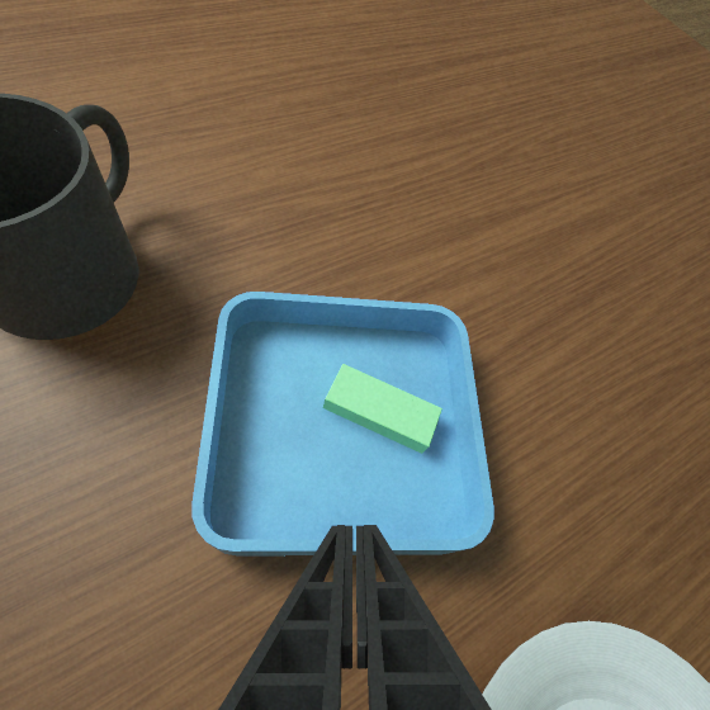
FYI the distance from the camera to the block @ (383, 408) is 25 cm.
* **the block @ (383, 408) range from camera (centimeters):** 25
